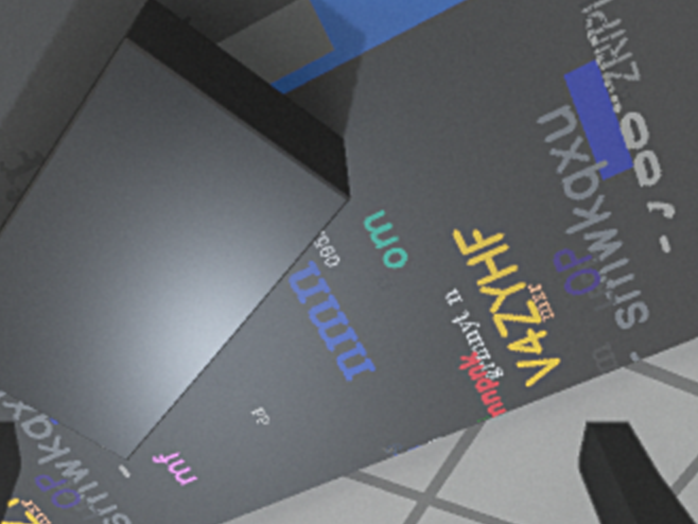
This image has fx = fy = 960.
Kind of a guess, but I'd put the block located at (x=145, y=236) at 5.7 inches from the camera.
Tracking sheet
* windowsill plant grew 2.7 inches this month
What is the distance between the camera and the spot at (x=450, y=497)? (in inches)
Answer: Roughly 9.6 inches
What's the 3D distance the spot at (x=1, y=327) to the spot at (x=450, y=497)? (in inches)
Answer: Roughly 5 inches
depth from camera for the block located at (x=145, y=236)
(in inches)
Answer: Roughly 6.4 inches
